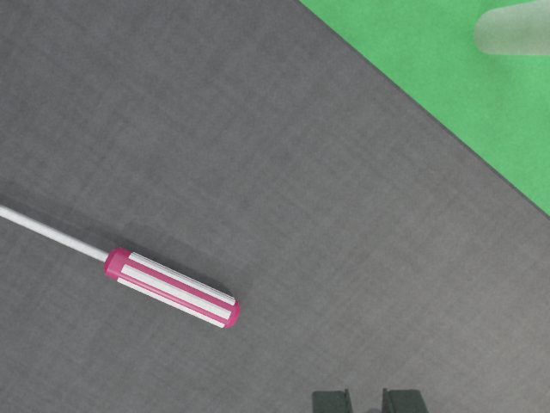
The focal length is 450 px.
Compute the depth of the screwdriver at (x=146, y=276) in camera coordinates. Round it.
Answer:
24cm
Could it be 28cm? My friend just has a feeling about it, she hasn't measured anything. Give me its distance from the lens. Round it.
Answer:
24cm
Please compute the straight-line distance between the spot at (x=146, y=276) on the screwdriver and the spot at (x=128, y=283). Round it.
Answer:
1cm
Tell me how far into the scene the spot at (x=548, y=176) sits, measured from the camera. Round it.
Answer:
106cm
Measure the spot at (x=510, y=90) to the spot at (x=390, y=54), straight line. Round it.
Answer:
28cm
